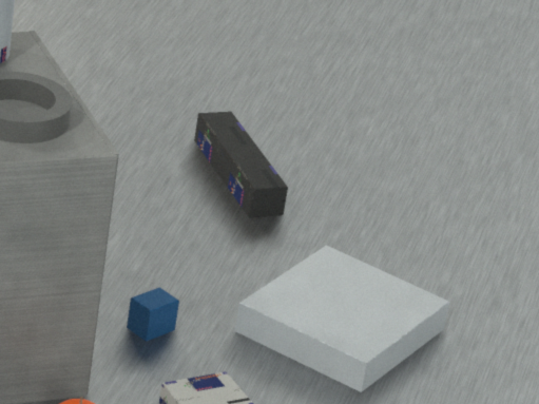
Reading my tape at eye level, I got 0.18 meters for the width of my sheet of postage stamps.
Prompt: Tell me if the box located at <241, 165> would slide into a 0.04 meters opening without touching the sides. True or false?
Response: false

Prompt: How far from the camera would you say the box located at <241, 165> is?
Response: about 3.05 meters

